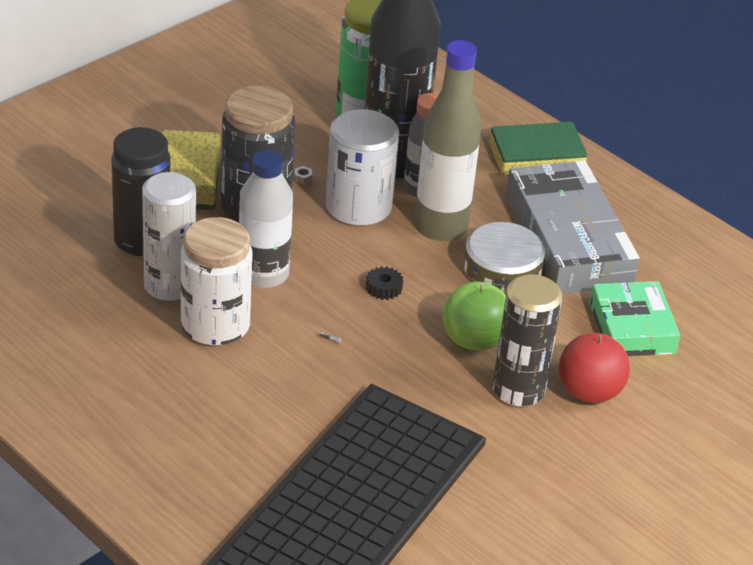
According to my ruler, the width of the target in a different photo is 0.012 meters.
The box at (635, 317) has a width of 0.08 meters.
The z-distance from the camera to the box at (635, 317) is 1.88 meters.
